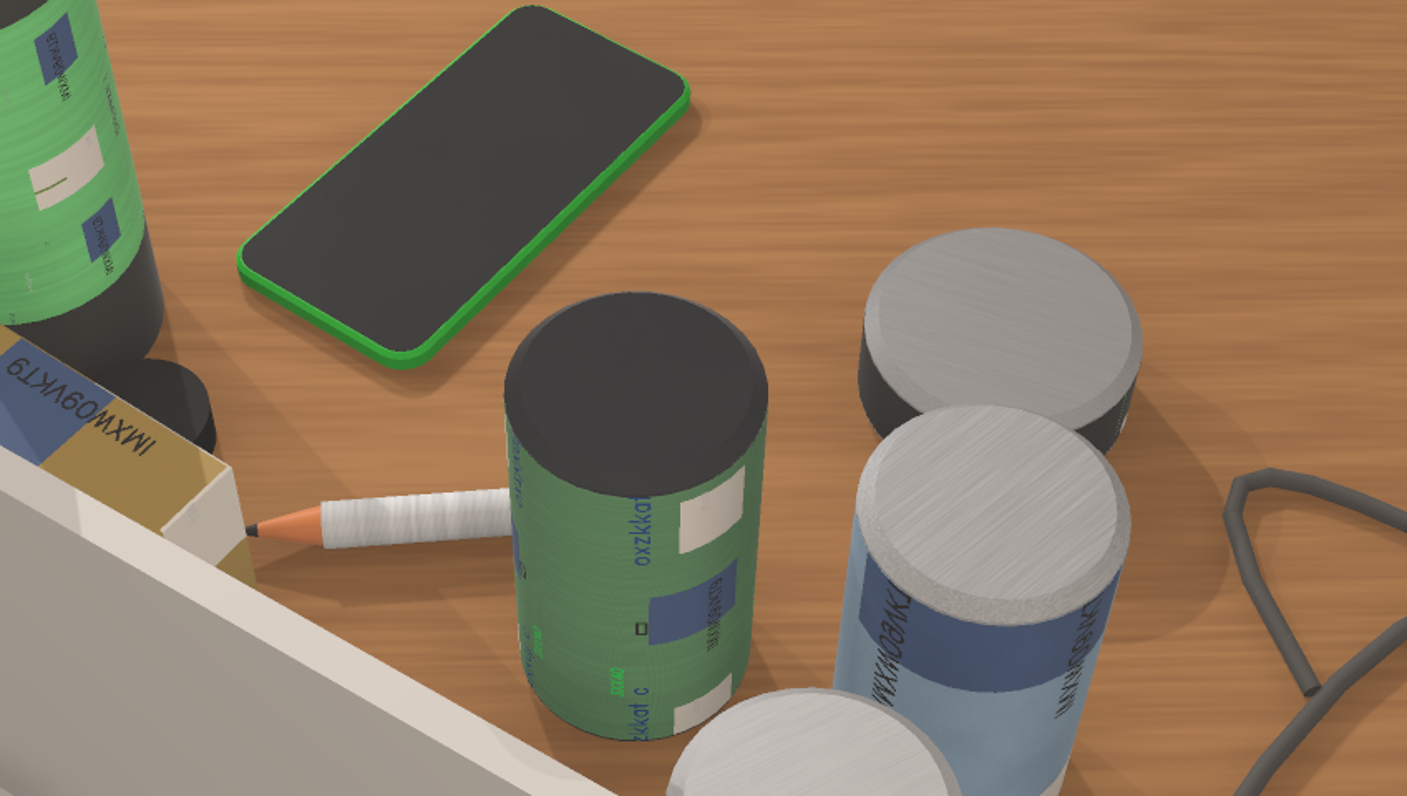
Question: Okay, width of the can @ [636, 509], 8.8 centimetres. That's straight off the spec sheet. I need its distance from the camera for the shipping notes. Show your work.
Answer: Actual size = 8.8 cm, as given
Edges: (511, 515), (759, 515)
Size in the image = 759 − 511 = 248 px
Focal length ≈ 2360 px
Depth = focal length × actual size ÷ size in the image = 2360 × 8.8 ÷ 248 = 83.7 cm
